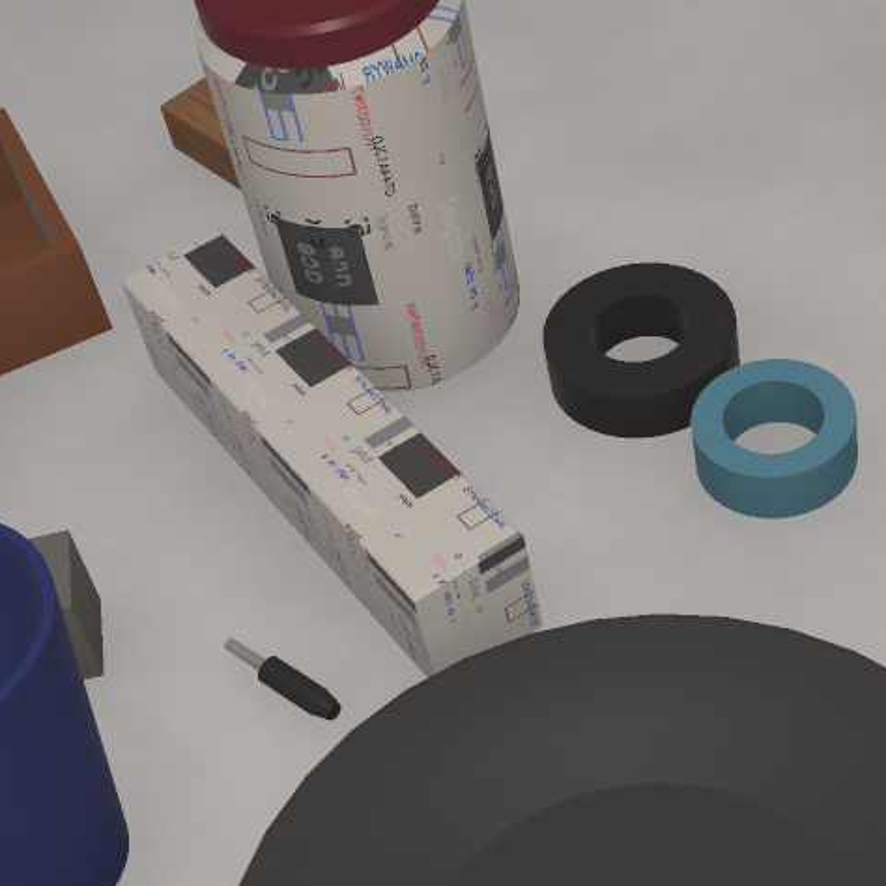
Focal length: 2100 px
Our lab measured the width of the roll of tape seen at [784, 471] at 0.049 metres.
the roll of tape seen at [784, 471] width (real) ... 0.049 metres.
